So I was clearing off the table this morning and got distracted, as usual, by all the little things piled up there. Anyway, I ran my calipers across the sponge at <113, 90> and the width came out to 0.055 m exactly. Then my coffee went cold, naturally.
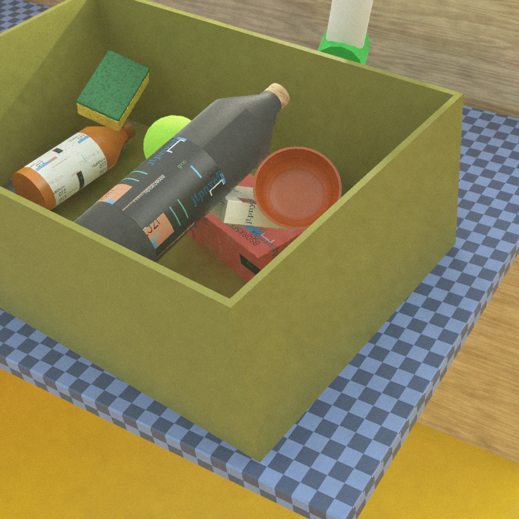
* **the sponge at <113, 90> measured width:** 0.055 m
